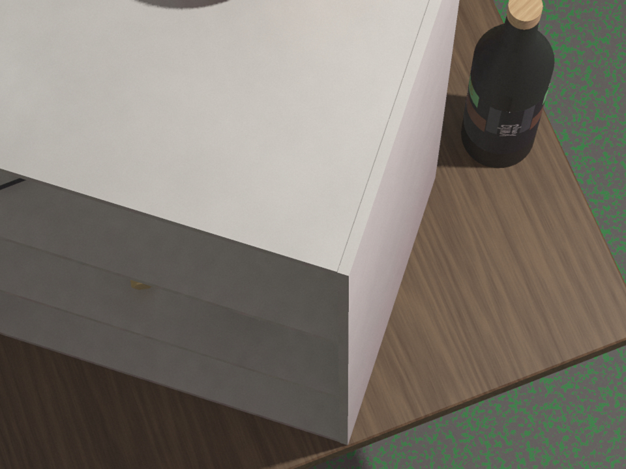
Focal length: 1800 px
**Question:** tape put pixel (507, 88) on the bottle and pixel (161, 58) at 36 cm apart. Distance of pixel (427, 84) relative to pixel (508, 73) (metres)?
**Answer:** Straight line: 0.21 metres.

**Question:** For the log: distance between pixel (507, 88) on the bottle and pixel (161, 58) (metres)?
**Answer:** Straight line: 0.36 metres.

